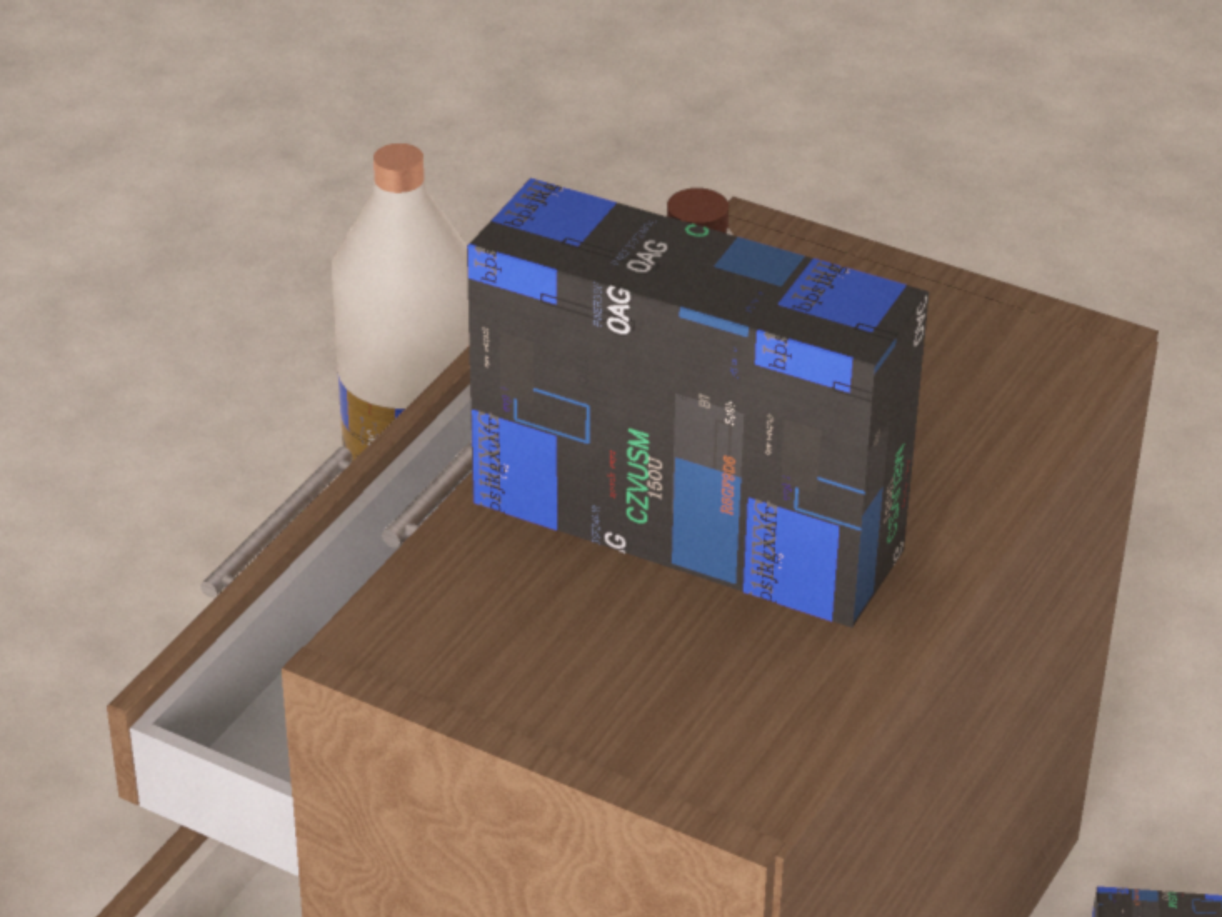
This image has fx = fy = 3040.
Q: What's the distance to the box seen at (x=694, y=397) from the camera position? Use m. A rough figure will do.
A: 1.4 m
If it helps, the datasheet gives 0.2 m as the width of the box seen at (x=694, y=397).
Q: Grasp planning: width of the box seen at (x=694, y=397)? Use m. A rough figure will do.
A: 0.2 m
